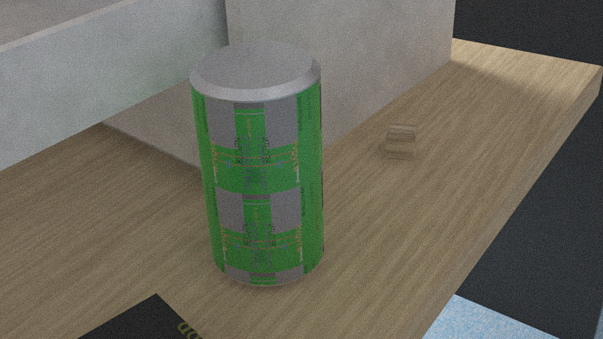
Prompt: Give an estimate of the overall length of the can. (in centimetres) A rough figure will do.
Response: Estimated 13 cm.

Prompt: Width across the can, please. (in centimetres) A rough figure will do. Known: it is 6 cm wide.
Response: 6 cm wide.

